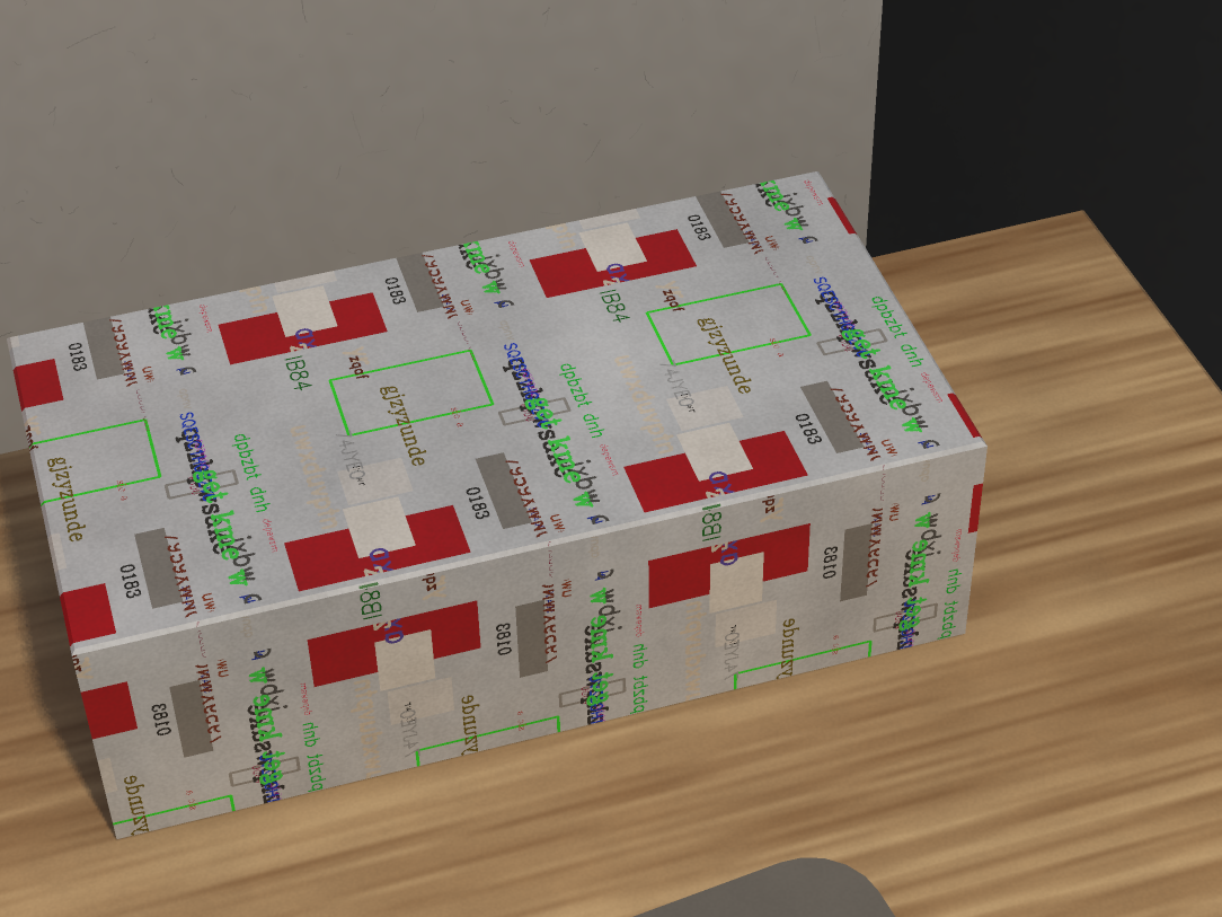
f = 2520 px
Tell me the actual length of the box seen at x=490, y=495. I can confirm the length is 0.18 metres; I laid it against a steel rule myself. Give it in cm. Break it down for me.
Actual size = 18.0 cm (your figure)
So the length is 18.0 cm.
